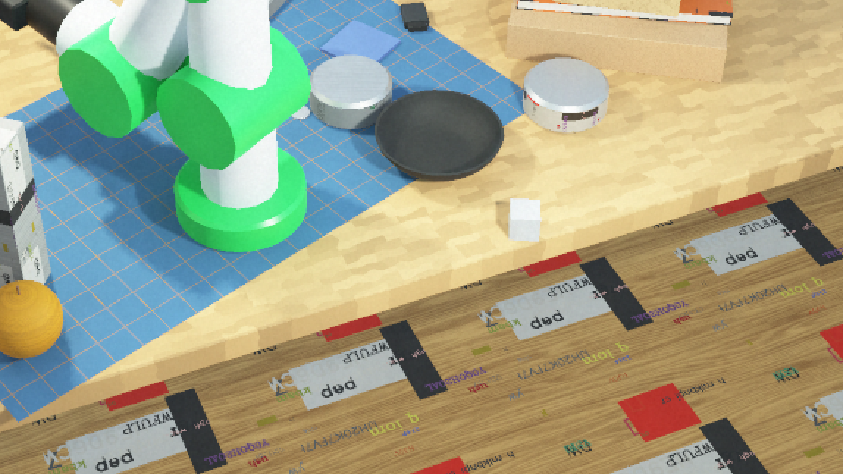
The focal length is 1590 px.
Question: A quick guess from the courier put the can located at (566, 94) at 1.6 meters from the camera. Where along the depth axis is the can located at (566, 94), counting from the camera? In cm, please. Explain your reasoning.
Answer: Real size ≈ 8.4 cm
Edge pixels: (523, 89), (607, 101)
Apparent size = √((607 − 523)² + (101 − 89)²) = 85 px
Depth = focal length × real size / apparent size = 1590 × 8.4 / 85 = 157.1 cm
